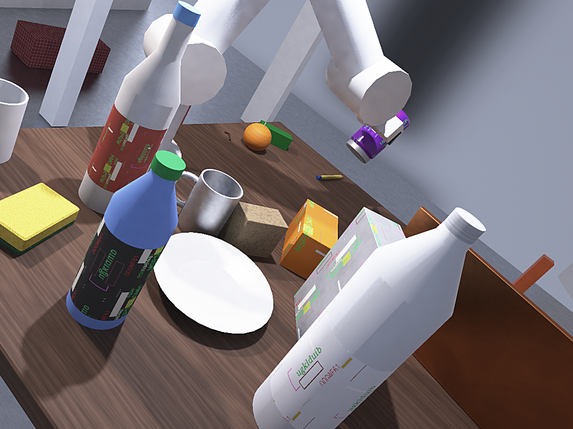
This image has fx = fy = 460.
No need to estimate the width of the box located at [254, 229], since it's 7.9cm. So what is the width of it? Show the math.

Real span = 7.9 cm (as stated)
So the width is 7.9 cm.
